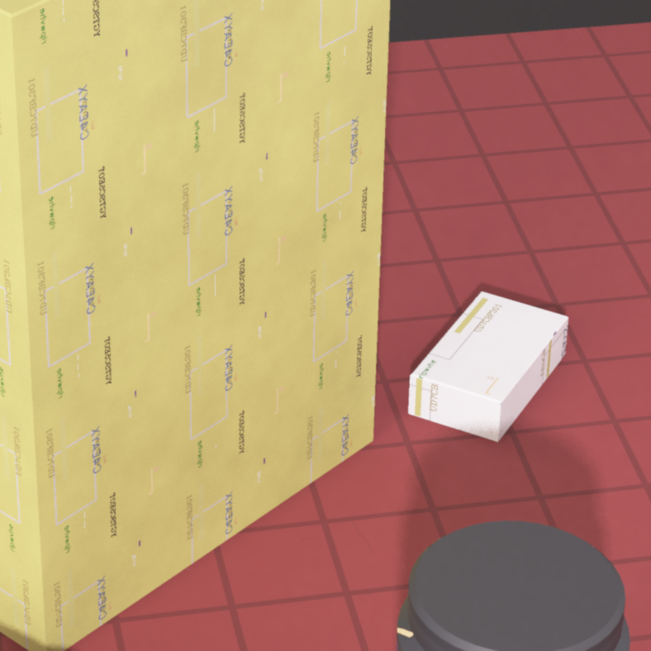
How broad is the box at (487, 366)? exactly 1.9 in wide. 1.9 in
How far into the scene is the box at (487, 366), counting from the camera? approx. 44.4 in
